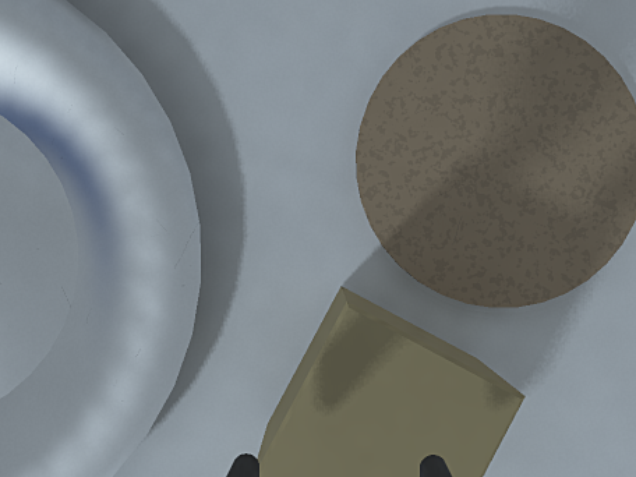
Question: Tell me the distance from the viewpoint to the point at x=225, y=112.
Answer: About 196 millimeters

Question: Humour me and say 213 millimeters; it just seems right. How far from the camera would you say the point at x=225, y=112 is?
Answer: About 196 millimeters

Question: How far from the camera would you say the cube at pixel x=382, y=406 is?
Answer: About 147 millimeters

